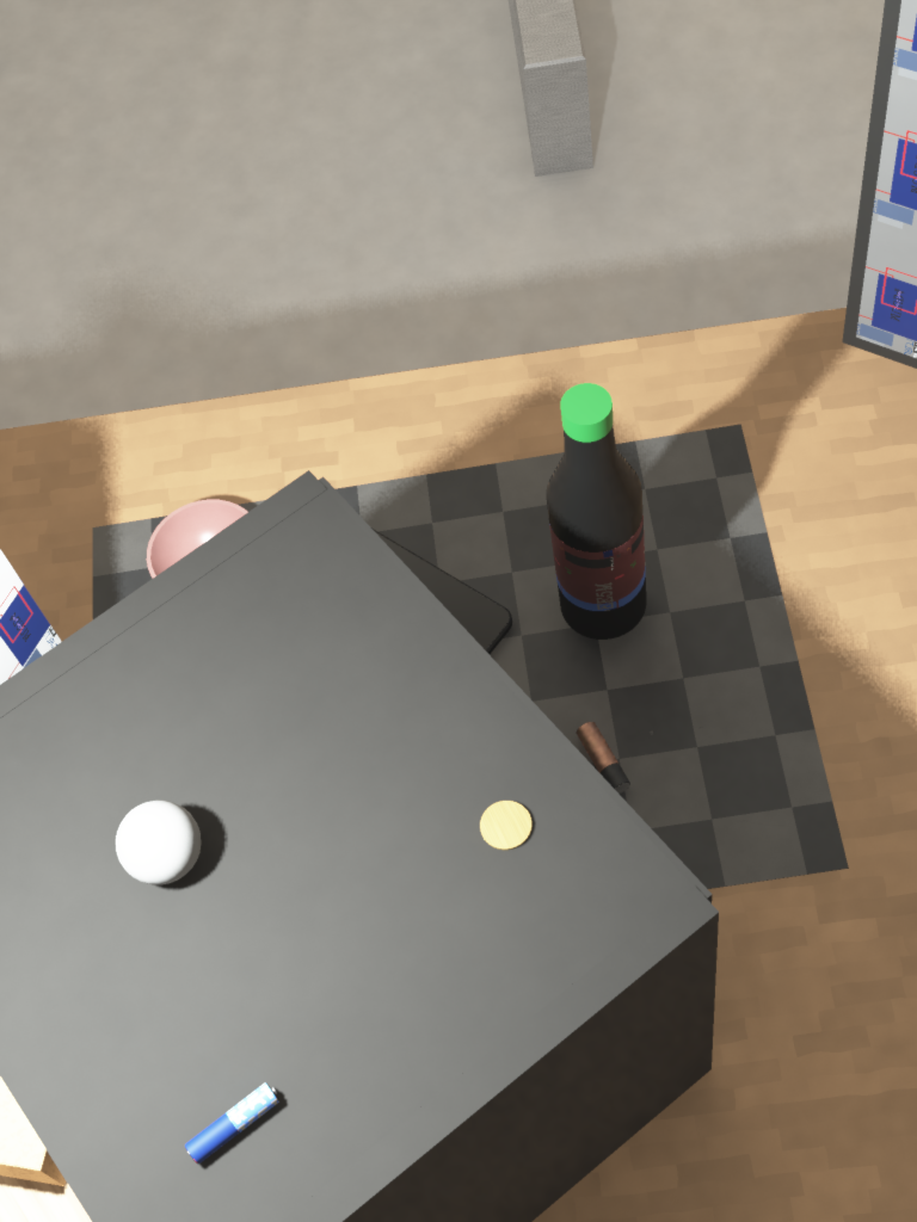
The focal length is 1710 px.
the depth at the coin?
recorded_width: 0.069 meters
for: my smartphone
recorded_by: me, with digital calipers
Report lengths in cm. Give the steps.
True size ≈ 2.4 cm
Edge pixels: (480, 825), (531, 825)
Apparent size = 531 - 480 = 51 px
Depth = focal length × true size / apparent size = 1710 × 2.4 / 51 = 80.5 cm
